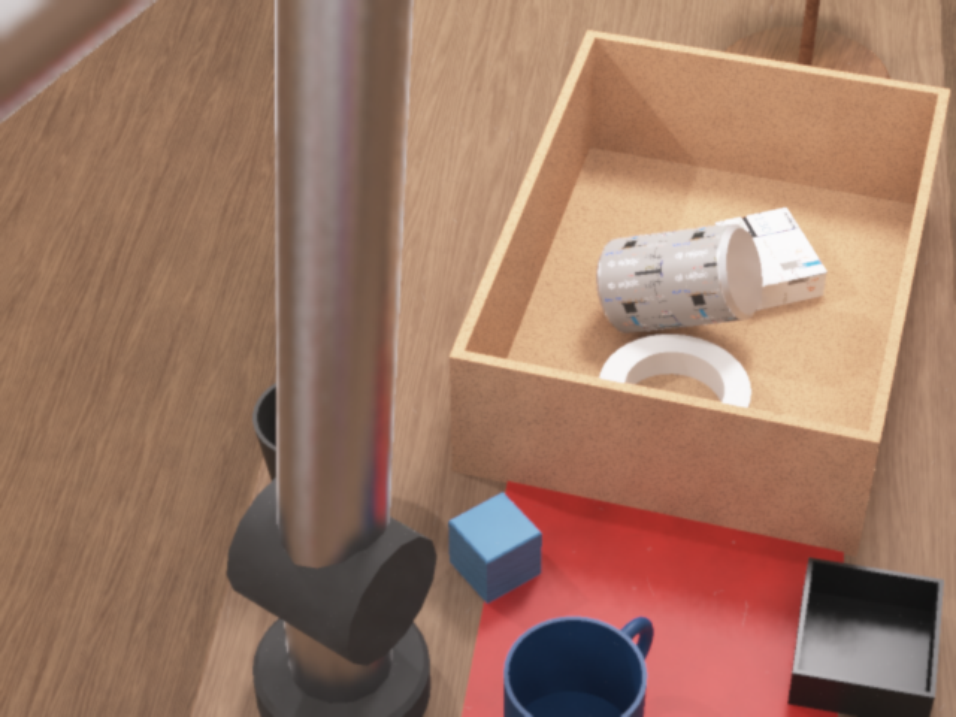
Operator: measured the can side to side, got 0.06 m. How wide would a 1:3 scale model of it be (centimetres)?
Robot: 2 centimetres.
